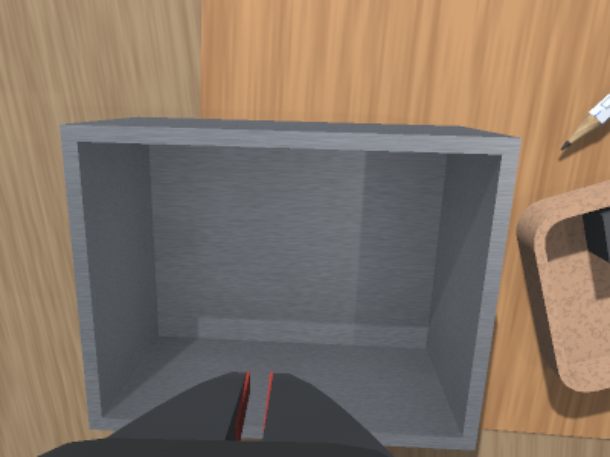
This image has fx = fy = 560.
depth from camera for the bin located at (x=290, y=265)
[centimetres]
27.5cm
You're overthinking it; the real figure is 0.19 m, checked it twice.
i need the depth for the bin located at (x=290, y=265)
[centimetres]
19cm
